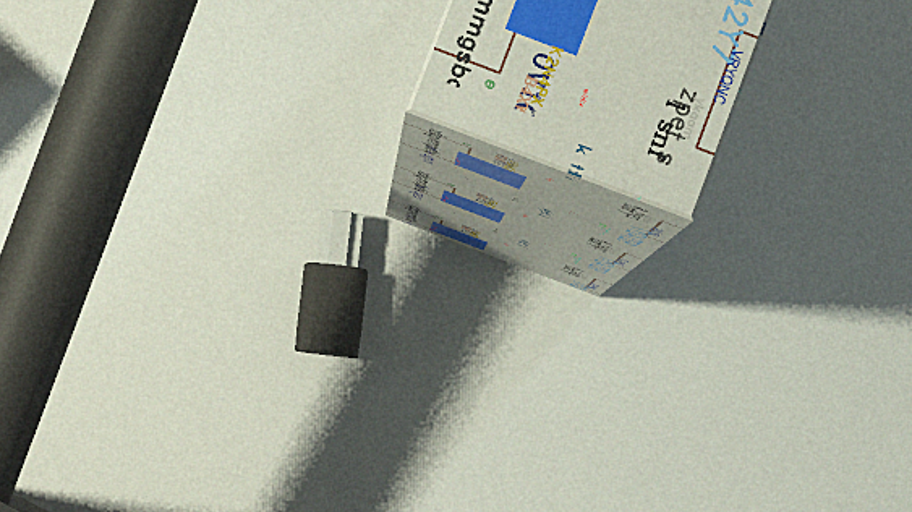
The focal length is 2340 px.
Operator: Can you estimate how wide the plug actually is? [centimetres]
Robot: 1.7
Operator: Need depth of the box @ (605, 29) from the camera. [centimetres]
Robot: 48.1
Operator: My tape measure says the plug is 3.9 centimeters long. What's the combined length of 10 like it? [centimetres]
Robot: 39
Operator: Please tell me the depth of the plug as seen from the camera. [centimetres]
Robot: 63.7
